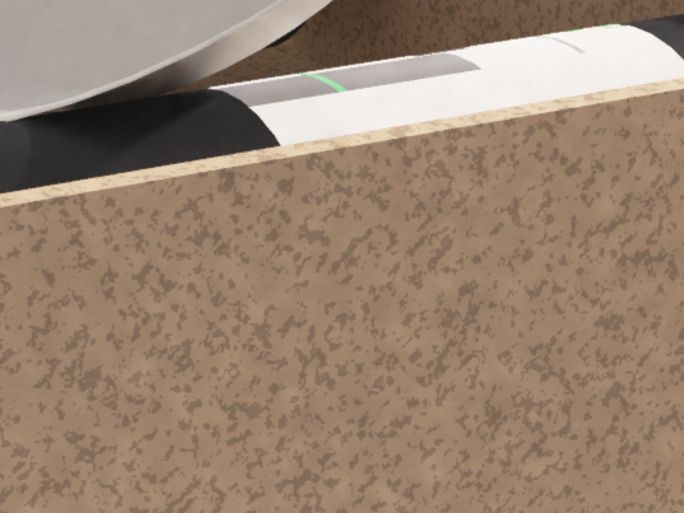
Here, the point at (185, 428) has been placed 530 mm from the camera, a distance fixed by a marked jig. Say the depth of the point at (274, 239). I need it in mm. 527mm
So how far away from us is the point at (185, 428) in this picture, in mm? 530mm
